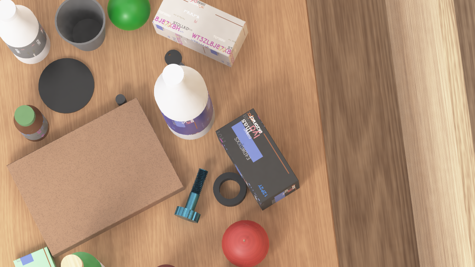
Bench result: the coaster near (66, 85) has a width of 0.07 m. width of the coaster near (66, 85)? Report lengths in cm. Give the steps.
Actual size ≈ 7.0 cm (from the question)
There's nothing to calculate: the width is 7.0 cm.
